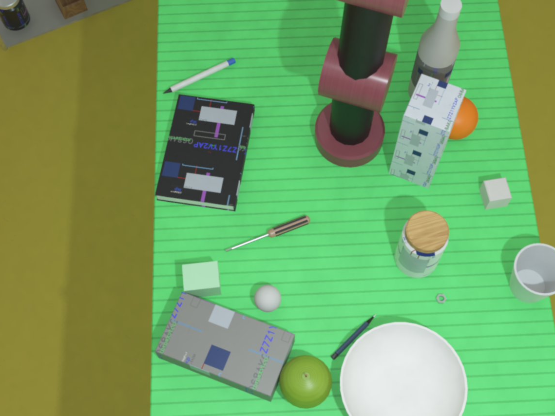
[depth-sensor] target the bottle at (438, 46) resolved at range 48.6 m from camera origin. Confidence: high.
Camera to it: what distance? It looks closer to 48.6 in, so I'd double-check that 48.6 m.
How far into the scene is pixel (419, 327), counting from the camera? 46.4 in
